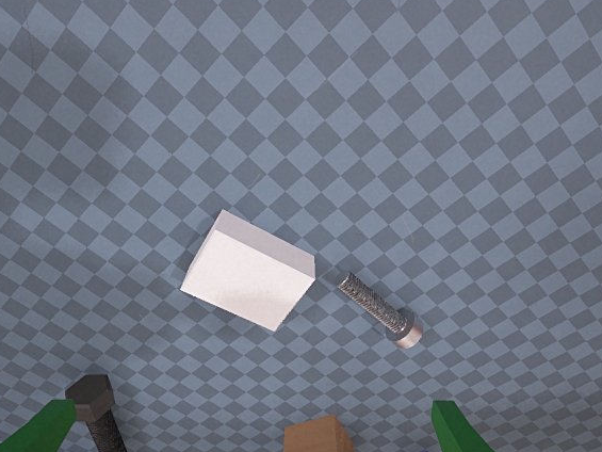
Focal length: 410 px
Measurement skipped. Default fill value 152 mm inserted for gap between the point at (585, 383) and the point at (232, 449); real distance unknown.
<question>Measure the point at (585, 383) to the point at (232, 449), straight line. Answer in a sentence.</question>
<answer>Going straight from the point at (585, 383) to the point at (232, 449) covers 187 mm.</answer>
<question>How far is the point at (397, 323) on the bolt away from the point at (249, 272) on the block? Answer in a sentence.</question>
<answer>The direct distance between the point at (397, 323) on the bolt and the point at (249, 272) on the block works out to 66 mm.</answer>
